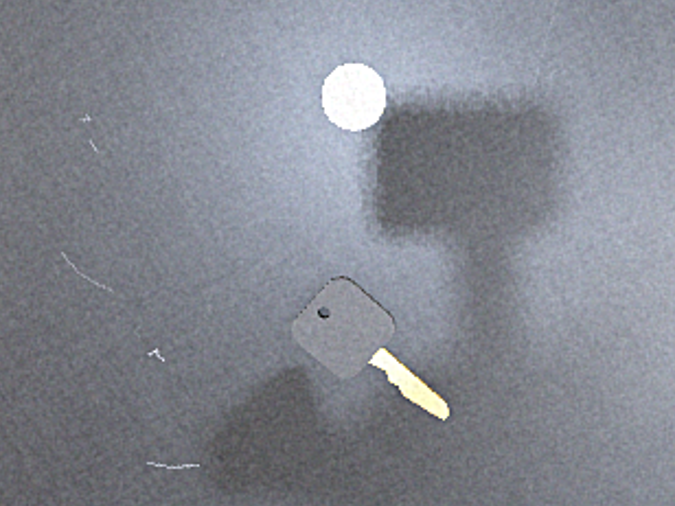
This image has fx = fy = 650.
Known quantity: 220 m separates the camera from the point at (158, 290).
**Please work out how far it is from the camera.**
About 223 mm, going by the photo. Is 220 m a typo?

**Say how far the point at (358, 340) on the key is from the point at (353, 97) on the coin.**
About 77 mm.

